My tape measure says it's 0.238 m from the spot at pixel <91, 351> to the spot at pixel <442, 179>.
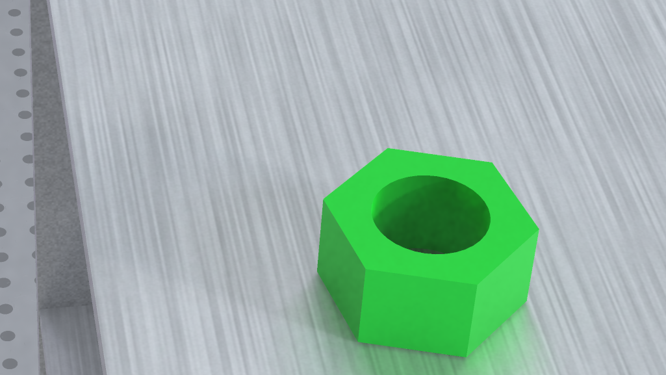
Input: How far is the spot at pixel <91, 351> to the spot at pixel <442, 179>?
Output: 0.238 m
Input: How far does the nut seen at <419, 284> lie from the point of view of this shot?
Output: 0.424 m
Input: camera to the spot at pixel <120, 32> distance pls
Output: 0.511 m
